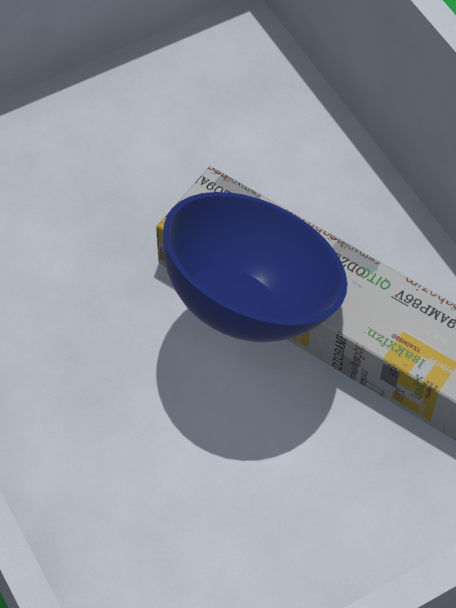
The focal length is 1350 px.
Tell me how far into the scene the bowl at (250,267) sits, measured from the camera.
0.654 m.

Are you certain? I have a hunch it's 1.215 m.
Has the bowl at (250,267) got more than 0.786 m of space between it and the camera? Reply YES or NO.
NO.

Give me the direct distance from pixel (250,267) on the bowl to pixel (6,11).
0.193 m.

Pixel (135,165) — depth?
0.734 m.

